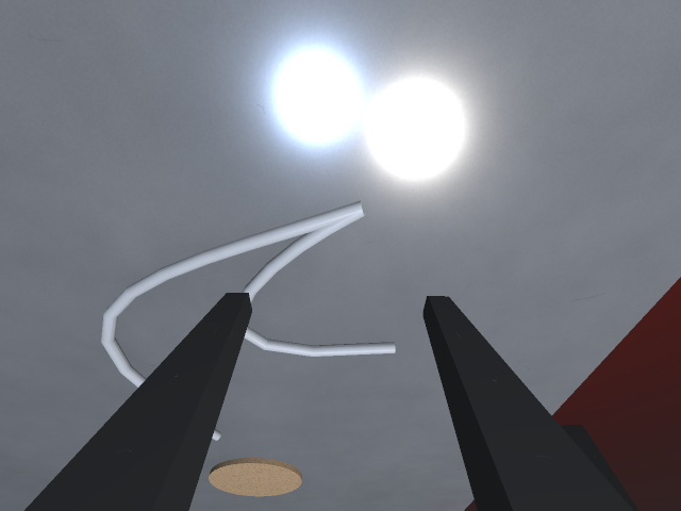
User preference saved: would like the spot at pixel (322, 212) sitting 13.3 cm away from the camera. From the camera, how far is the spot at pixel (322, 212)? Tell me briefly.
11.7 cm from the camera.

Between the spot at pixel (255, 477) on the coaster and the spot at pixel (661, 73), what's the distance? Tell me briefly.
36.2 cm or so.

